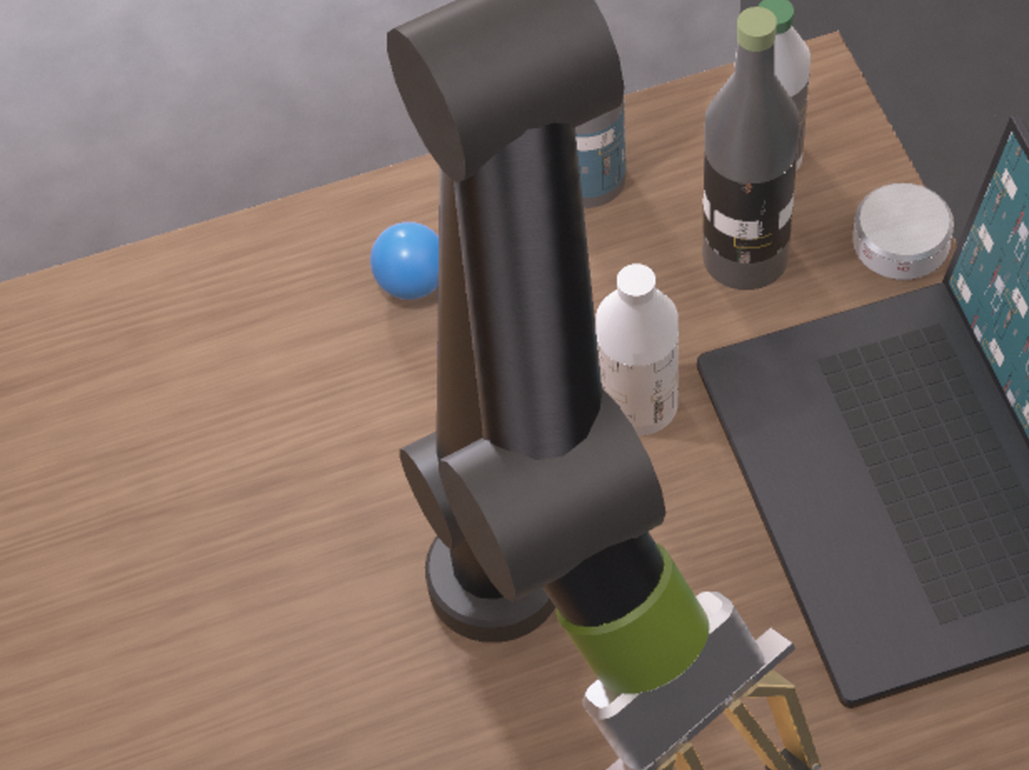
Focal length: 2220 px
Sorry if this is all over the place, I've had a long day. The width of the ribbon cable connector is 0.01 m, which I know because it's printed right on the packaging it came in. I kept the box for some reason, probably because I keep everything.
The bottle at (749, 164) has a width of 0.07 m.
